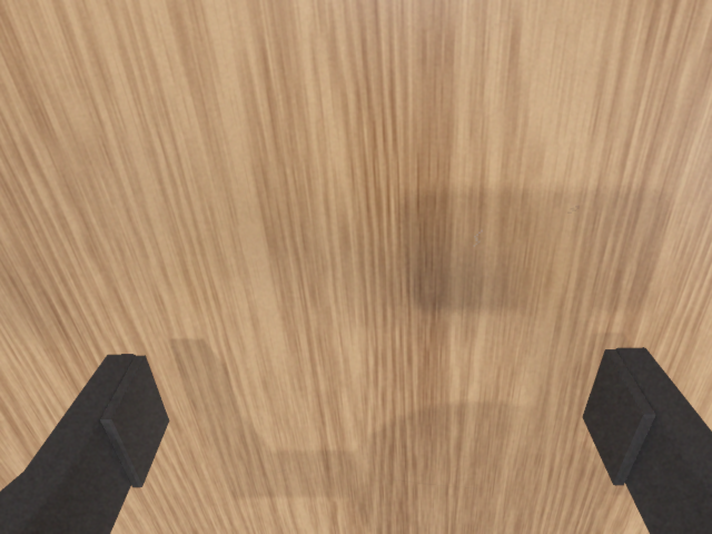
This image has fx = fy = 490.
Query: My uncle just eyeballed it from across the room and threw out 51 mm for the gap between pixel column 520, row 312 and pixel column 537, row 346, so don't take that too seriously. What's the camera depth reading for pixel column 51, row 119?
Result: Approx. 97 mm
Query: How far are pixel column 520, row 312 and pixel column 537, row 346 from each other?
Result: Approx. 13 mm
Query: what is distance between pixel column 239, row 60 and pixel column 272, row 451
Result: Approx. 114 mm
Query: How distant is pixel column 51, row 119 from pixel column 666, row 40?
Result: Approx. 117 mm
